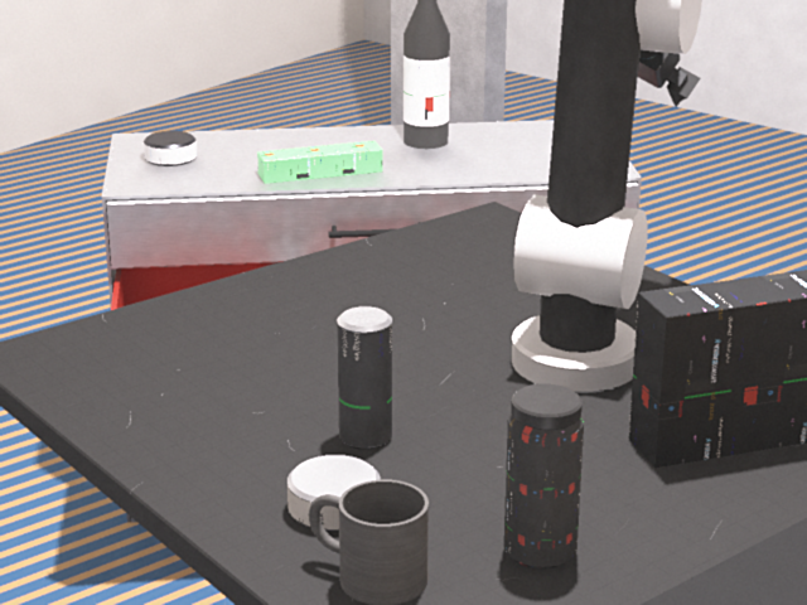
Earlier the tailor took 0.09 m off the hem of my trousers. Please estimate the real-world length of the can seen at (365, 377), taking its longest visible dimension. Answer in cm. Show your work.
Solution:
Distance from the camera: about 157.9 cm
Opposite edges: (364, 306), (364, 449)
Span in the image = 449 - 306 = 143 px
Focal length: about 1620 px
Physical span = distance from the camera * span in the image / focal length = 157.9 * 143 / 1620 = 13.9 cm
